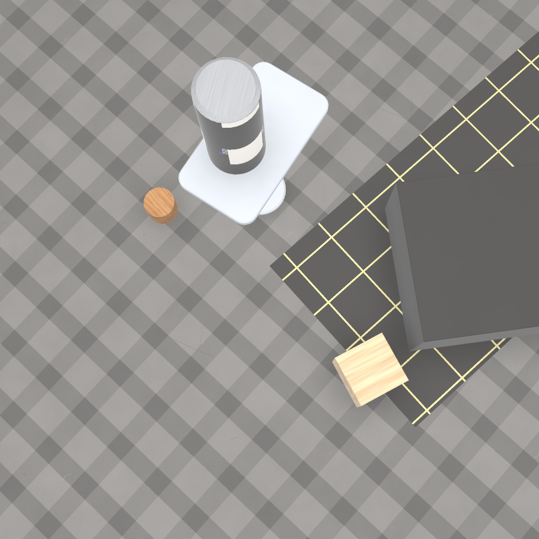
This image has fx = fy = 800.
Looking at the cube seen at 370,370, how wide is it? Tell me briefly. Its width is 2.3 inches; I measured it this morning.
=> Width-wise, the cube seen at 370,370 comes in at 2.3 inches.
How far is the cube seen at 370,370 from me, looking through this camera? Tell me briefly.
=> The depth at the cube seen at 370,370 is 31.2 inches.
